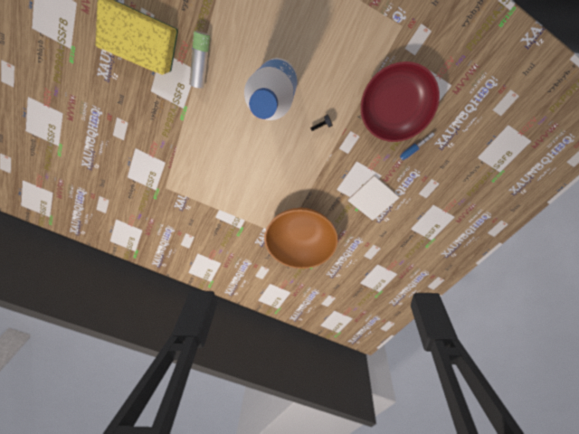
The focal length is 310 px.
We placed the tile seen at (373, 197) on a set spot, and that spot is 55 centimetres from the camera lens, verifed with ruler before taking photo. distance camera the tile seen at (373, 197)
55 centimetres
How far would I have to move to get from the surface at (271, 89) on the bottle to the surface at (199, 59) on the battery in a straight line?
16.2 centimetres
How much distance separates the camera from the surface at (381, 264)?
64 centimetres
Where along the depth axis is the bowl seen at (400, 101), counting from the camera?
46 centimetres
